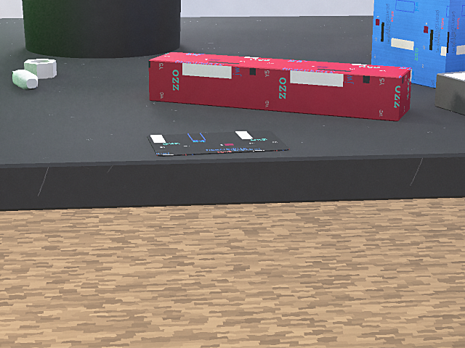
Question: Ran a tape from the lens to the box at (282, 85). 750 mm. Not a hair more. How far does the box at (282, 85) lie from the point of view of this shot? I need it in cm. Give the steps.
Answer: Depth = 75.0 cm (given)
So the depth is 75.0 cm.
